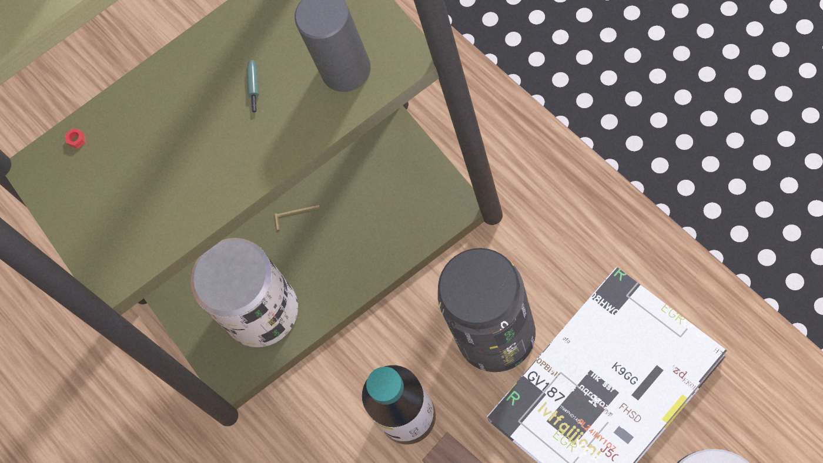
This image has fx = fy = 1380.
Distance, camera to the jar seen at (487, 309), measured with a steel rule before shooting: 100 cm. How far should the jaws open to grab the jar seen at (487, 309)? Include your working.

Depth ≈ 100.0 cm (given)
Opposite edges: (448, 325), (526, 294)
Span in pixels = √((526 − 448)² + (325 − 294)²) = 84 px
Physical span = depth × span in pixels ÷ focal length = 100.0 × 84 ÷ 1380 = 6.1 cm
